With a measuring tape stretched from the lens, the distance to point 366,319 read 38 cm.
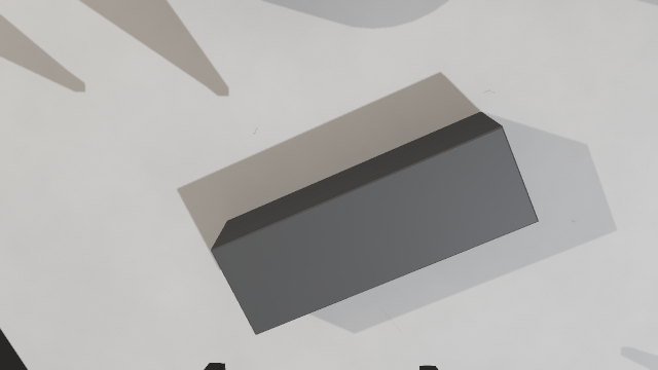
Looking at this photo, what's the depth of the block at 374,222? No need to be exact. 31 cm
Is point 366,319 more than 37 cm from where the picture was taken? yes
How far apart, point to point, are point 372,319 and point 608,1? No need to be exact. 22 cm
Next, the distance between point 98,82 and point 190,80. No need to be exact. 5 cm
